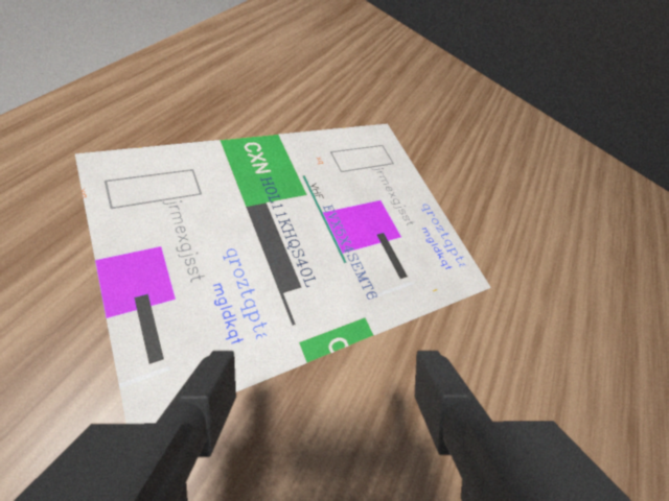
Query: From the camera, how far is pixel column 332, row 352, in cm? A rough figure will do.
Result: 25 centimetres
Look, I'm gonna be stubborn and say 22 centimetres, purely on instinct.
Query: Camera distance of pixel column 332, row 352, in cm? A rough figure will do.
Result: 25 centimetres
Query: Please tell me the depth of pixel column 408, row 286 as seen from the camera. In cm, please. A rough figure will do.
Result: 30 centimetres
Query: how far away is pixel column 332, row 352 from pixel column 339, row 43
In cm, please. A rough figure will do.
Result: 39 centimetres
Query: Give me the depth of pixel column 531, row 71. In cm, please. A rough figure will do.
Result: 58 centimetres
